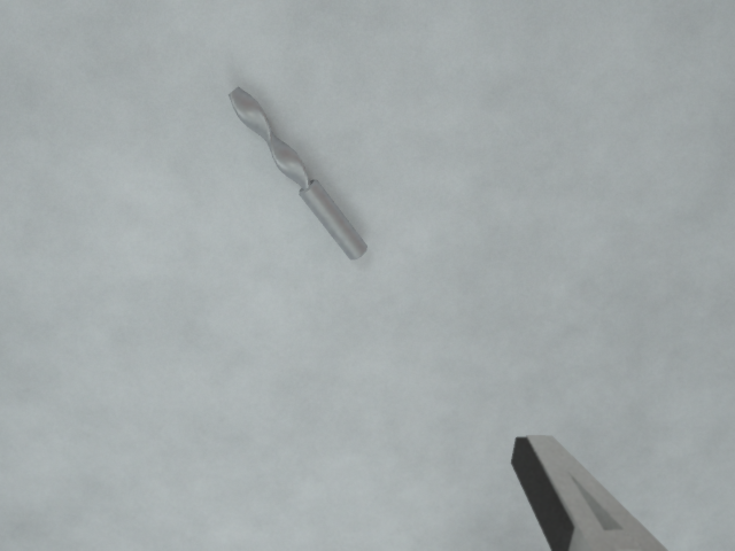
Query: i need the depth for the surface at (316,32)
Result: 273 mm
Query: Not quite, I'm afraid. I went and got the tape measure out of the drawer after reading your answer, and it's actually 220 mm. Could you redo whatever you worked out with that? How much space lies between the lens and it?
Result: 220 mm
